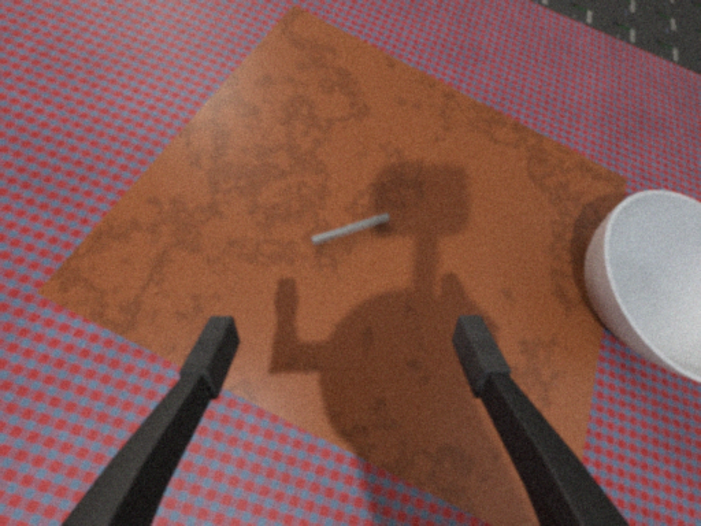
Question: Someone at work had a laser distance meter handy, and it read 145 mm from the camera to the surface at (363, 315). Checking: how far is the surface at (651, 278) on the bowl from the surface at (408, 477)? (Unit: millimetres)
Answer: 185 mm

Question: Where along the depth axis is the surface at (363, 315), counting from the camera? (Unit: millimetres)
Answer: 145 mm

